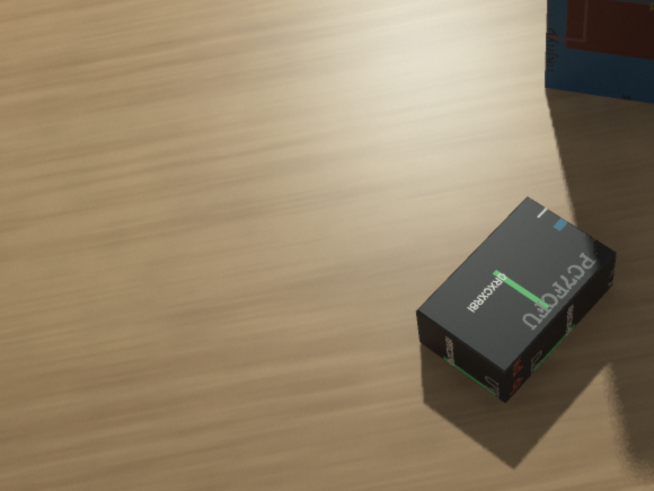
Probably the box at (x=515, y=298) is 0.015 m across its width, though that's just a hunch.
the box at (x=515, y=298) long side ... 0.076 m.
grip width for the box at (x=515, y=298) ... 0.051 m.
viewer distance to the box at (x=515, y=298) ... 0.517 m.
